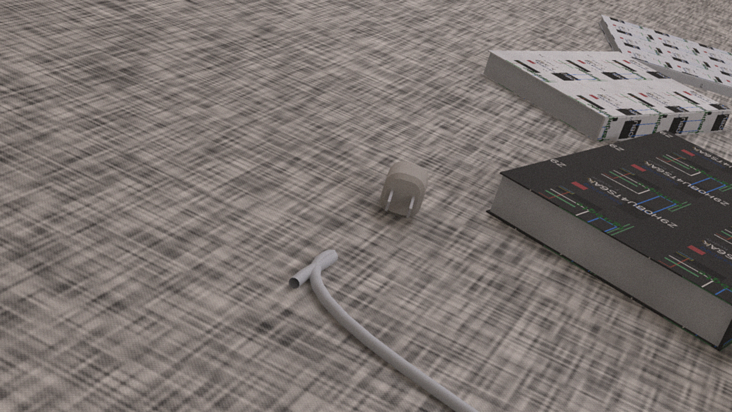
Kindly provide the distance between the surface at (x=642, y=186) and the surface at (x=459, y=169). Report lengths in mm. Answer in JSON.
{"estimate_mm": 120}
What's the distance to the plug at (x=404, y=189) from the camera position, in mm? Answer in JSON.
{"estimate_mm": 613}
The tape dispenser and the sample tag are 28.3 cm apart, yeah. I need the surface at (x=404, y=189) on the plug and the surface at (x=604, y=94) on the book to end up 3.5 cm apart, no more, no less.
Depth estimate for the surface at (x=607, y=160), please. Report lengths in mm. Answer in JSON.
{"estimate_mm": 728}
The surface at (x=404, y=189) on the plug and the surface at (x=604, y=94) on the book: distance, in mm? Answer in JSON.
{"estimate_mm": 348}
